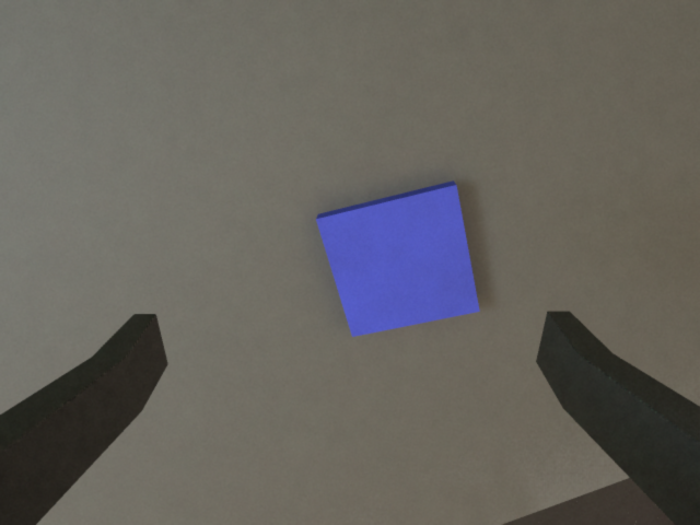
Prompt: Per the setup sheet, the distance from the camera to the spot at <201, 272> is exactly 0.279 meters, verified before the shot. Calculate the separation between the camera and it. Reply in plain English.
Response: 0.279 meters, going by the figure you gave.

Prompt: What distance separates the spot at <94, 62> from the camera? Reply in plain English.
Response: It's 0.235 meters away.

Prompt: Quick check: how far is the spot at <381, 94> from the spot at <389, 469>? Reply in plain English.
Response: Straight line: 0.26 meters.

